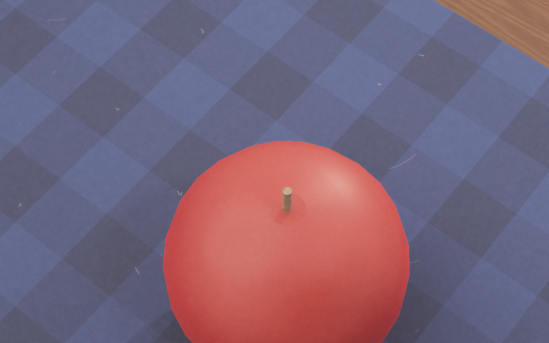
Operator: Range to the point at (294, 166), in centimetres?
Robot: I'd estimate 33.8cm.
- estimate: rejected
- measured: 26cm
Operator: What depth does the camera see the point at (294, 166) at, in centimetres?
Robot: I'll go with the given 26cm.
